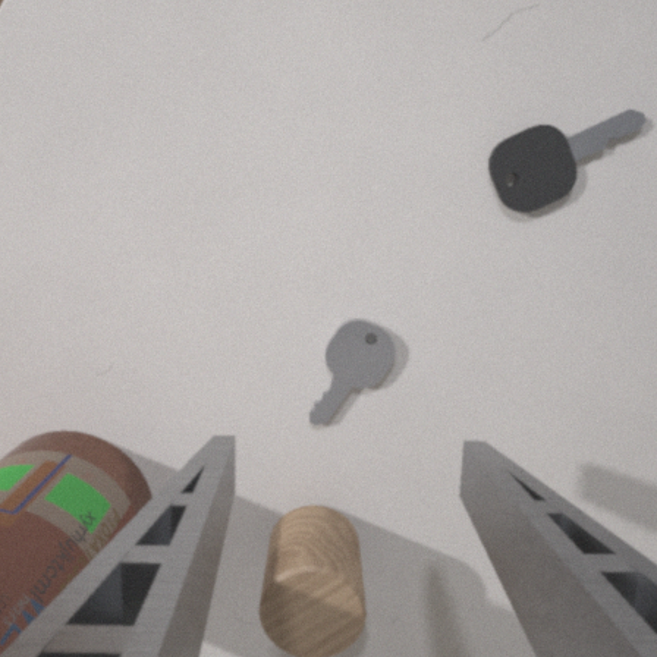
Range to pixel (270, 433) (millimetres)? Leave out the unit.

186

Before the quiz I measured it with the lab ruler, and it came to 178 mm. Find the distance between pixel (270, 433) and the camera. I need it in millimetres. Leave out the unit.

178

